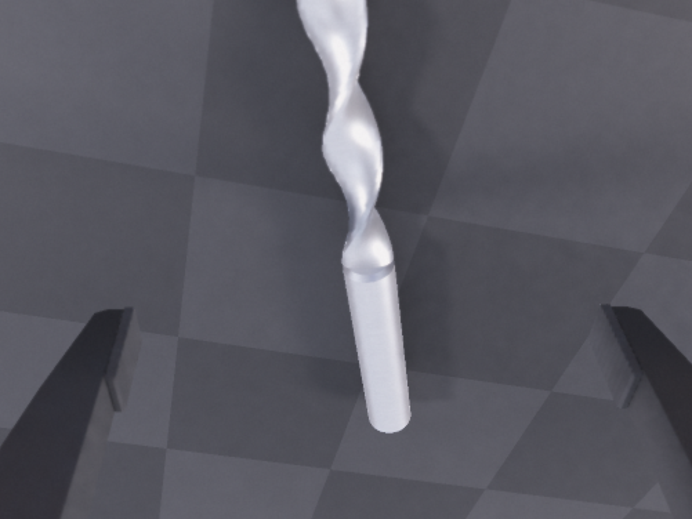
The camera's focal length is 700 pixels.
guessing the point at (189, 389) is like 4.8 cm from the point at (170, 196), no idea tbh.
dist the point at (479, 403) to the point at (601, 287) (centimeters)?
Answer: 4.8
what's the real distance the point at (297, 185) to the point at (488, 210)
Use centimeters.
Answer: 4
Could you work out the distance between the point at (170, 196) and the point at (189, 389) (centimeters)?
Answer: 6.3
